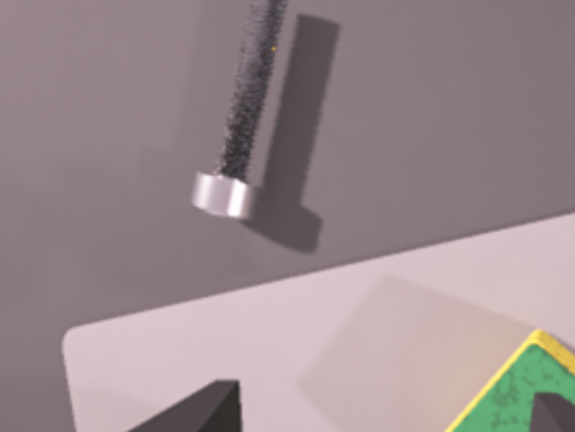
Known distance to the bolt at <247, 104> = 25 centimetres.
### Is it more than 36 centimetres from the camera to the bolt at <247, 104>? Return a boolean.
false

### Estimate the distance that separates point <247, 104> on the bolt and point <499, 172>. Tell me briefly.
10.7 centimetres

